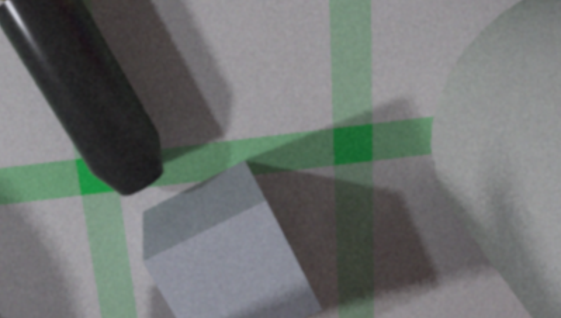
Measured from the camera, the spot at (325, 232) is 140 mm away.
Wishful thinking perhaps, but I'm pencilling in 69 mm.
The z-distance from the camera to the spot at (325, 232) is 140 mm.
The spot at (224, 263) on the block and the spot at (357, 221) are 40 mm apart.
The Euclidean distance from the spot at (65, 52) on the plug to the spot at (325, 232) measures 69 mm.
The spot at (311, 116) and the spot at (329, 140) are 7 mm apart.
